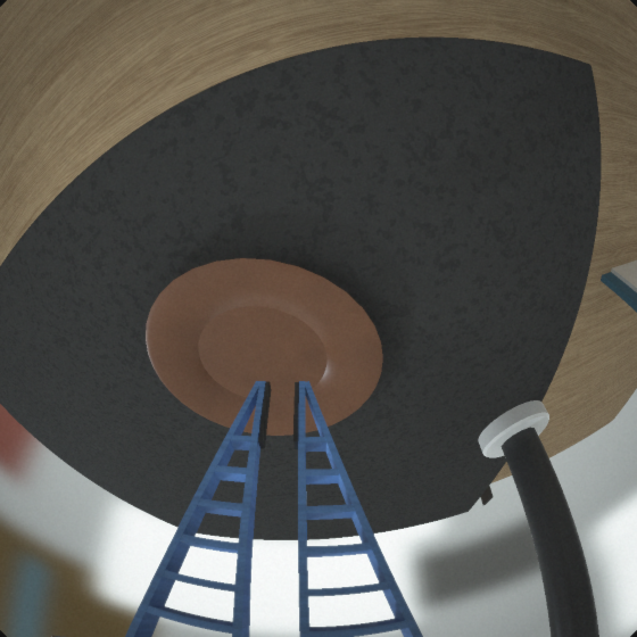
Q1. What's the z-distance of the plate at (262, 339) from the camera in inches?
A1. 6.3

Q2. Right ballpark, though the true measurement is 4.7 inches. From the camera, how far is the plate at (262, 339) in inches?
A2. 4.7

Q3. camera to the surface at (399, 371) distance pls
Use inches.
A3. 5.4

